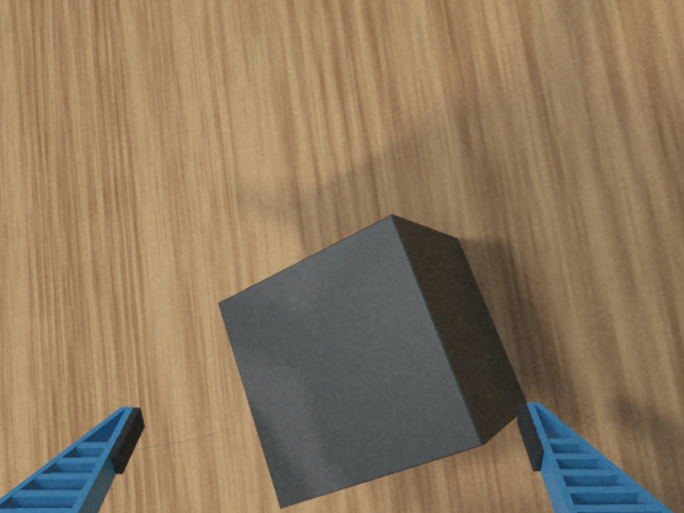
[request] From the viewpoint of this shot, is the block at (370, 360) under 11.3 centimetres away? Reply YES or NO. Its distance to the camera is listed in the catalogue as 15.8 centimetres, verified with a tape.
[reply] NO.
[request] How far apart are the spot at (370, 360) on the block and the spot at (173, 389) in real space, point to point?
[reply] 14.6 centimetres.
